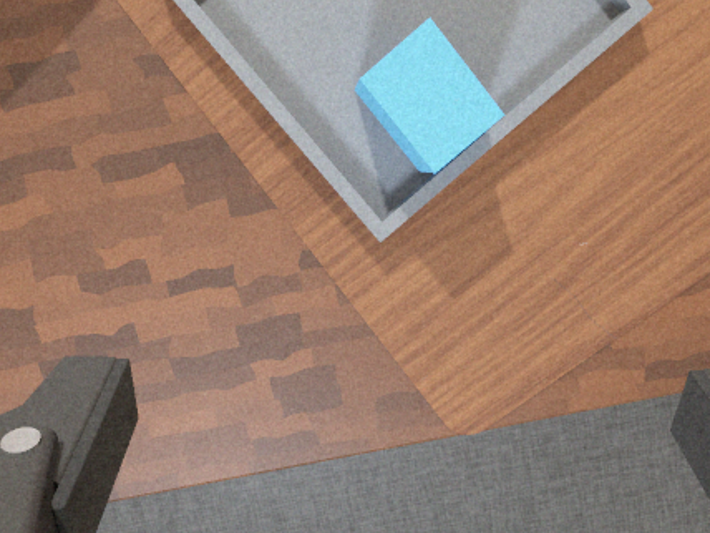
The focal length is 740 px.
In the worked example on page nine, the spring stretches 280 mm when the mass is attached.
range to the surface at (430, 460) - 1194 mm
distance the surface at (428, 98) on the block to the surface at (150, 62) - 135 mm
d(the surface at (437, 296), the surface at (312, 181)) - 82 mm
